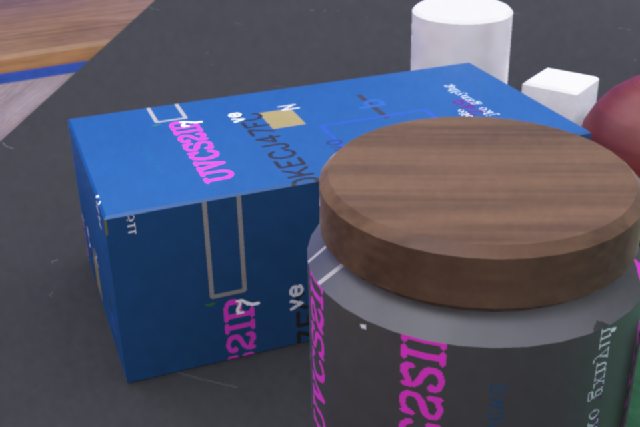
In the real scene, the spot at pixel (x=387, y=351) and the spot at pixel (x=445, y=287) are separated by 2 cm, point to point.
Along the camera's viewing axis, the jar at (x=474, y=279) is 17 cm out.
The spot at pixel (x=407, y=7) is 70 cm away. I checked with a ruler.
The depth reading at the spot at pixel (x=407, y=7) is 70 cm.
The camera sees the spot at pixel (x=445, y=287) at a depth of 18 cm.
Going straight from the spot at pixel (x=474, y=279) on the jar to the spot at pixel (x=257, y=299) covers 13 cm.
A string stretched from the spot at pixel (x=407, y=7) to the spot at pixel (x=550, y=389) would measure 55 cm.
